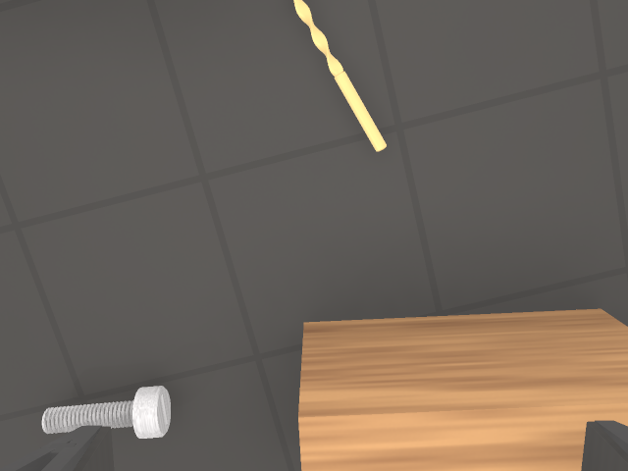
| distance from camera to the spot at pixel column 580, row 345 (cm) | 14.2 |
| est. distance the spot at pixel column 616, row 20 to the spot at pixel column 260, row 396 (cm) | 15.2 |
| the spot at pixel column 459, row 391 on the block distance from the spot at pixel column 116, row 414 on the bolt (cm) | 10.3 |
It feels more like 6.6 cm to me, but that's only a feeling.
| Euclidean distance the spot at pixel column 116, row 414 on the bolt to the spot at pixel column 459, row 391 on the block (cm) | 10.3 |
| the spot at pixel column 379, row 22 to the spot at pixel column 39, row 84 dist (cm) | 9.7 |
